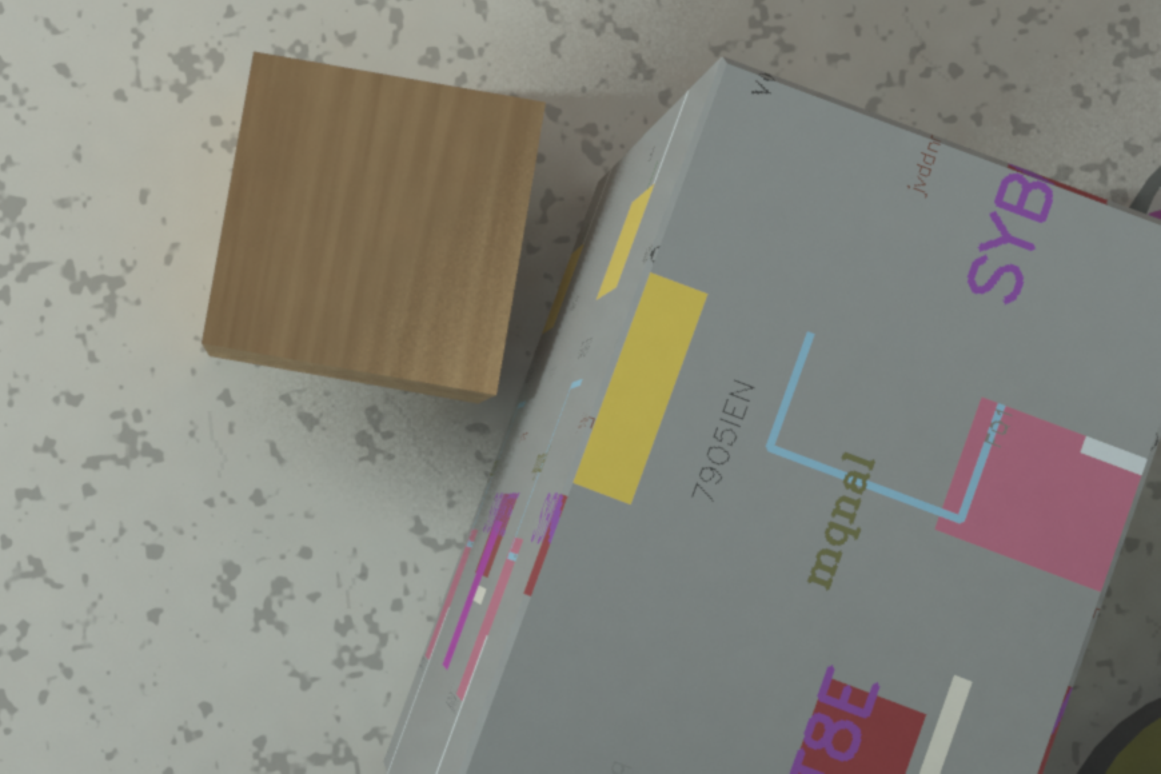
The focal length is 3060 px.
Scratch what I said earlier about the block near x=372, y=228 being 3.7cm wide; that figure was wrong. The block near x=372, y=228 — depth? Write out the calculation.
Real span: about 4.6 cm
Endpoints: (227, 202), (520, 254)
Apparent span = sqrt((520 - 227)^2 + (254 - 202)^2) = 298 px
Distance = focal length * real span / apparent span = 3060 * 4.6 / 298 = 47.2 cm
